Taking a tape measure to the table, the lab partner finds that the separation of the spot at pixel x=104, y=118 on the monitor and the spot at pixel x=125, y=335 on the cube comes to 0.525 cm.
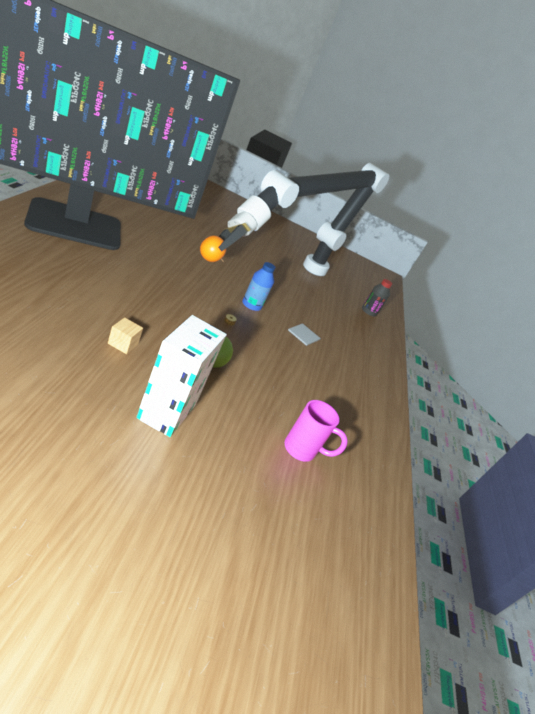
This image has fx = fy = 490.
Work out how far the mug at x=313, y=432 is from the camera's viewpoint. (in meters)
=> Approx. 0.867 m.
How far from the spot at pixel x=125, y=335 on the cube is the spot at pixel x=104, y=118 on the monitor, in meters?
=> I think there's been a mix-up: it looks like 0.525 m, not 0.525 cm.
